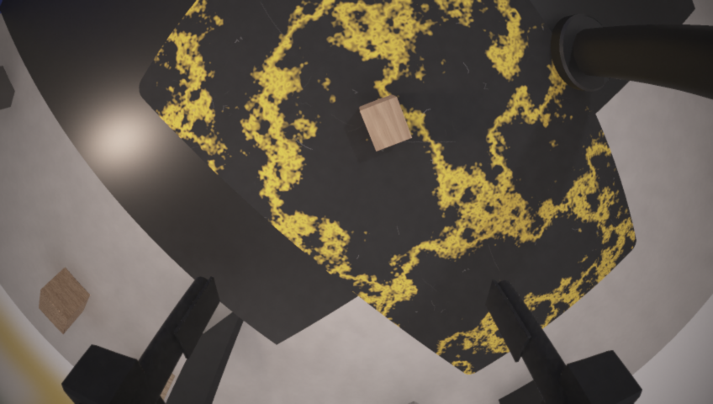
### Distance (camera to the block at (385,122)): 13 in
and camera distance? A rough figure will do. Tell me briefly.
That's 13 in.

